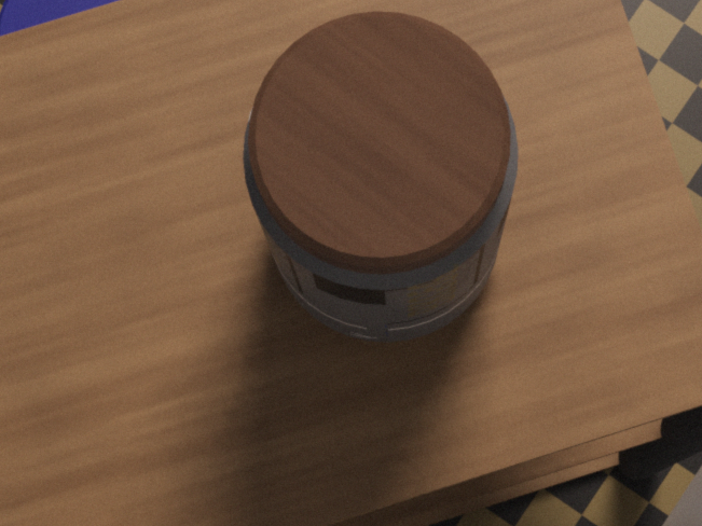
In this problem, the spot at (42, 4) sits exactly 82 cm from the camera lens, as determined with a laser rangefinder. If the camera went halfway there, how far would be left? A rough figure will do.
41 cm
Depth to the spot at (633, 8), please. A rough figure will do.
93 cm
